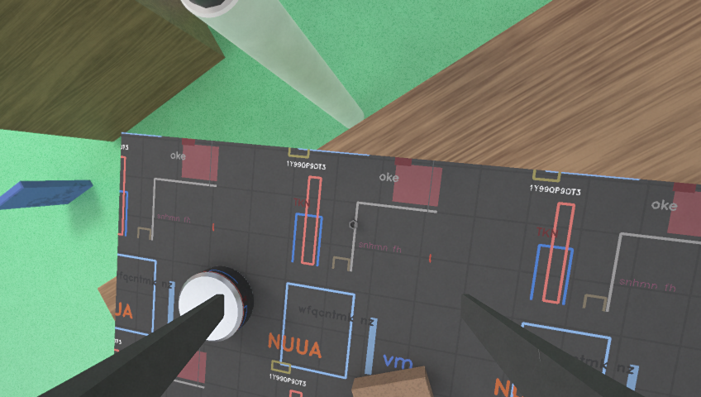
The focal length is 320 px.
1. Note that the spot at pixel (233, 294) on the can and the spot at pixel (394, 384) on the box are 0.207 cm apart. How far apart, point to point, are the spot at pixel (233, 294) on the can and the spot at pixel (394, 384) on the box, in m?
About 0.207 metres, going by the photo. Is 0.207 cm a typo?
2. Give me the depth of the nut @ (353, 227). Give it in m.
0.372 metres.
